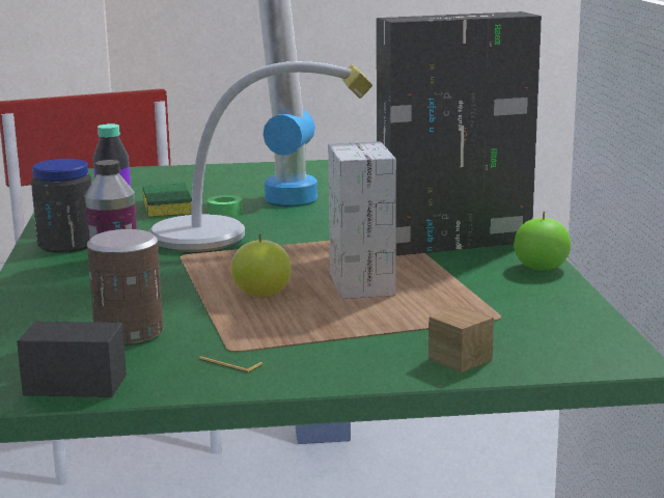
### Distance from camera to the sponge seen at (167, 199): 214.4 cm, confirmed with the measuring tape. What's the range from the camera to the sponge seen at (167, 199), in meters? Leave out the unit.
2.144

